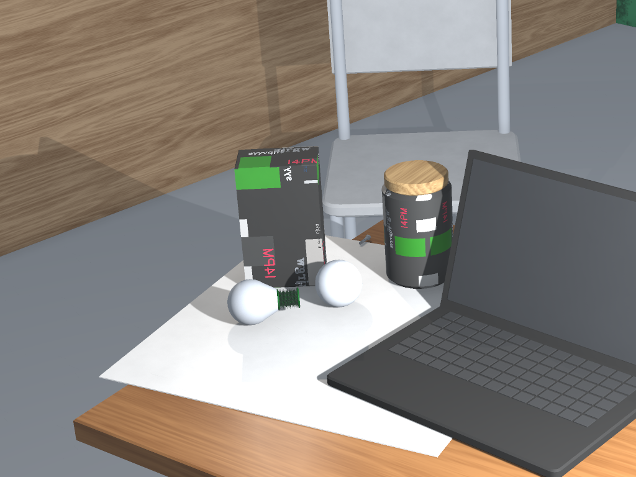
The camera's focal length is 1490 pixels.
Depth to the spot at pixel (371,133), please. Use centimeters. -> 485
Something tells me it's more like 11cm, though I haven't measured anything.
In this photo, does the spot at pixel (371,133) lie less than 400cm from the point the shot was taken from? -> No
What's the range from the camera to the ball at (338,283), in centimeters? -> 176
